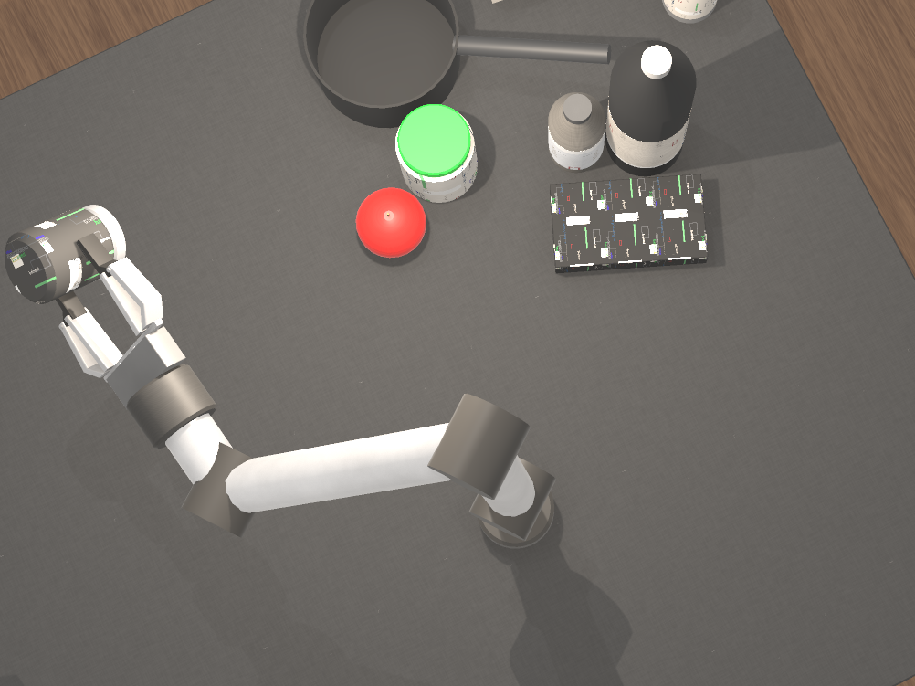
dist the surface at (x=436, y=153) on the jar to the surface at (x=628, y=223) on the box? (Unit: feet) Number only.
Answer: 0.8
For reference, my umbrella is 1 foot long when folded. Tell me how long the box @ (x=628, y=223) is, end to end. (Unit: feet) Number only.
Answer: 0.5
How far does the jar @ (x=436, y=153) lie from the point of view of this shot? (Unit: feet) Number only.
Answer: 7.7
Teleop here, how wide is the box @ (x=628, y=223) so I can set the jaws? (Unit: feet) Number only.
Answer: 0.3
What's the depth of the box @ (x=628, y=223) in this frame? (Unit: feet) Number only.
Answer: 7.9
